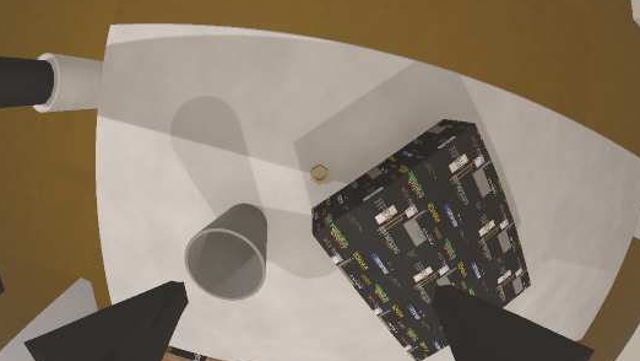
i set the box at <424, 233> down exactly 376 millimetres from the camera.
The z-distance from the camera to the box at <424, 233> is 376 millimetres.
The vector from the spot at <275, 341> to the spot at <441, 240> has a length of 406 millimetres.
